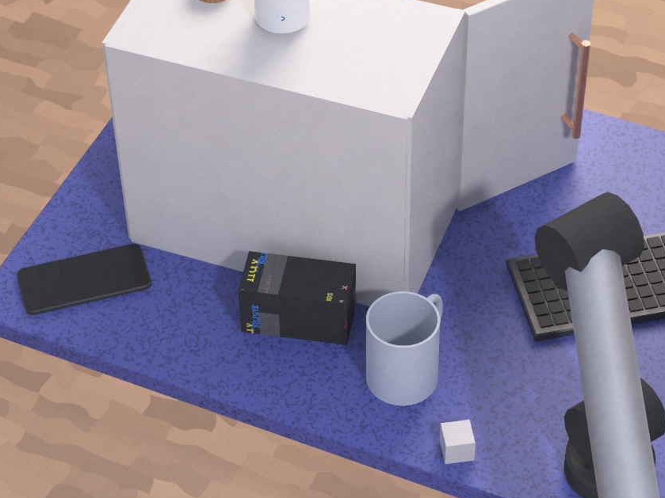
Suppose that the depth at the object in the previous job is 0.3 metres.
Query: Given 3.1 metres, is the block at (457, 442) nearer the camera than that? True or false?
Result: True
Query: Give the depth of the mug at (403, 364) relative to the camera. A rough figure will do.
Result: About 2.2 metres
